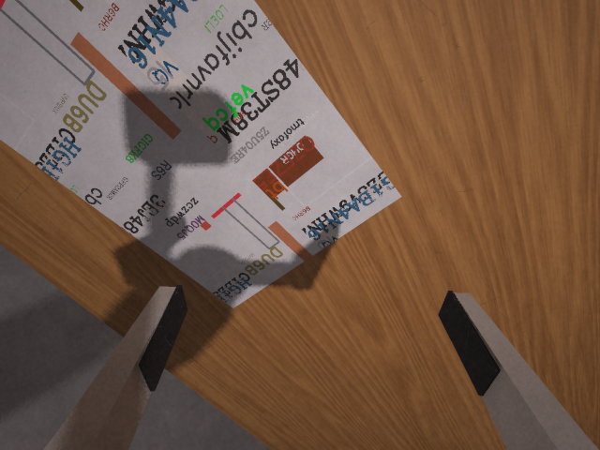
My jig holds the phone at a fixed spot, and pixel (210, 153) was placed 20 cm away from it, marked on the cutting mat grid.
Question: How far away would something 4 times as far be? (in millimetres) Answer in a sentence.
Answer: That comes to 800 millimetres.

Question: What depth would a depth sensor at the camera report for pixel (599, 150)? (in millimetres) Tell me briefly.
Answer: 196 millimetres.

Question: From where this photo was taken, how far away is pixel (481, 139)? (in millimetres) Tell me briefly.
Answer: 193 millimetres.

